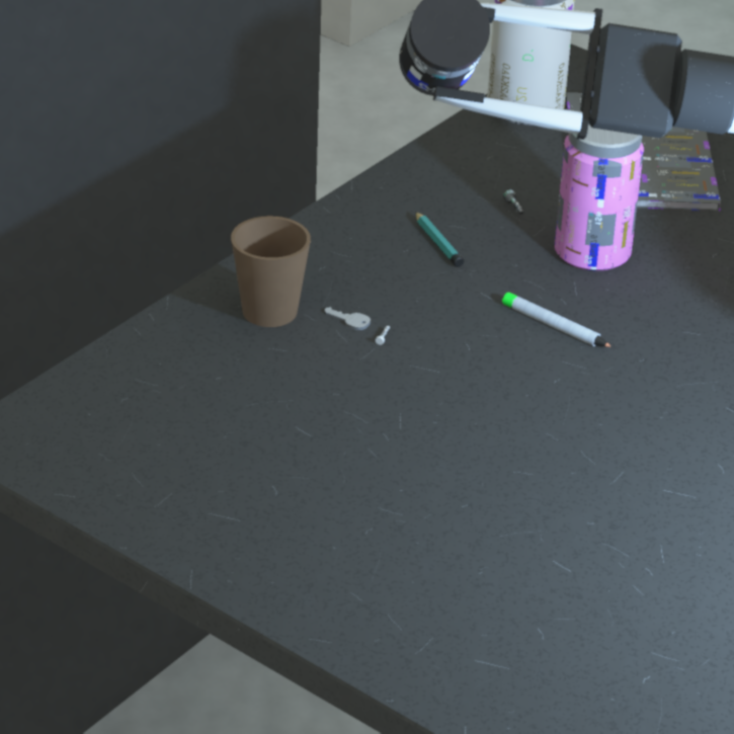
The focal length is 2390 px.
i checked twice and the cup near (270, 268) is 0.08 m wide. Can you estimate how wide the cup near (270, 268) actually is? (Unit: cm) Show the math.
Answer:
Actual size ≈ 8.0 cm (as stated)
Answer: 8.0 cm
